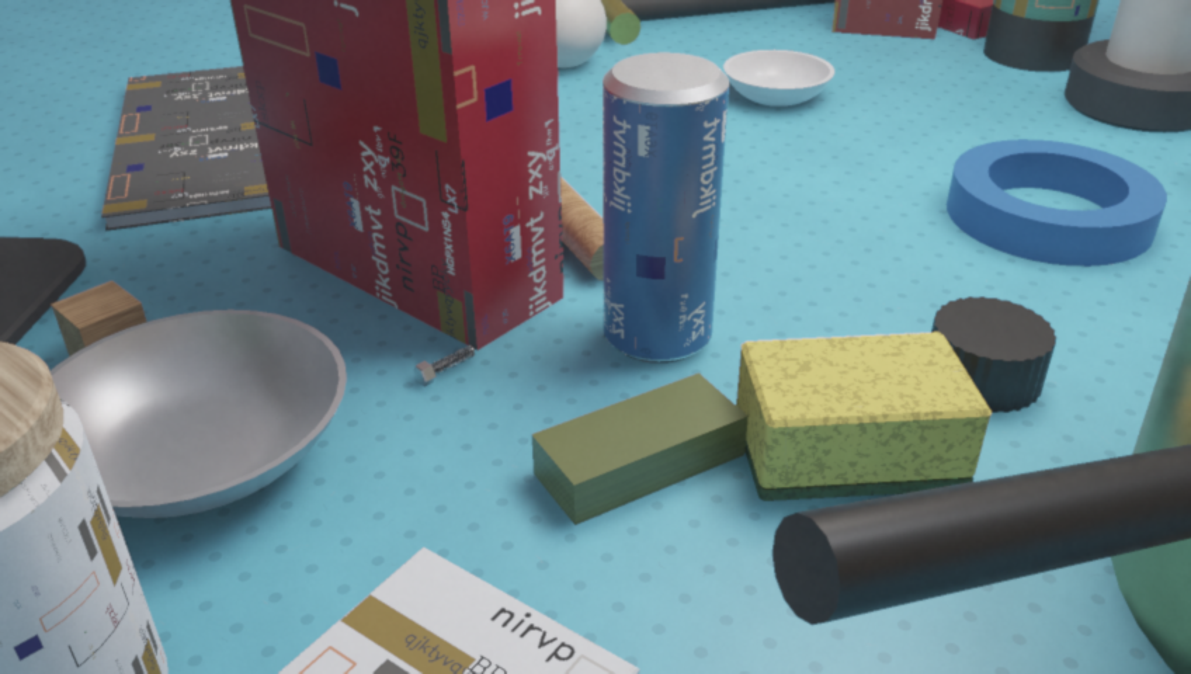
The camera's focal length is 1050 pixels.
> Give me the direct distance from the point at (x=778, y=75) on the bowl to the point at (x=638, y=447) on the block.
Around 0.464 meters.
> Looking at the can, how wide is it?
Around 0.051 meters.
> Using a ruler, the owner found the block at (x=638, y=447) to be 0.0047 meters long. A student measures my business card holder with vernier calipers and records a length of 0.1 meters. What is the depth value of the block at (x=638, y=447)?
Around 0.411 meters.
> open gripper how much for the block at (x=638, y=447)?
Around 0.04 meters.
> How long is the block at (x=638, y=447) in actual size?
I think there's been a mix-up: it looks like 0.086 meters, not 0.0047 meters.
